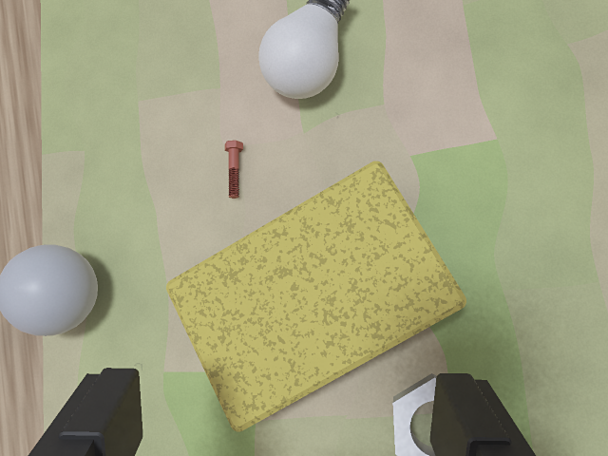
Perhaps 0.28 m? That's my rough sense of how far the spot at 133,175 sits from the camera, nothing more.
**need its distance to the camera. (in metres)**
0.254 m

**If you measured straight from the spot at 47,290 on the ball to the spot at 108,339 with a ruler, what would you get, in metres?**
0.042 m

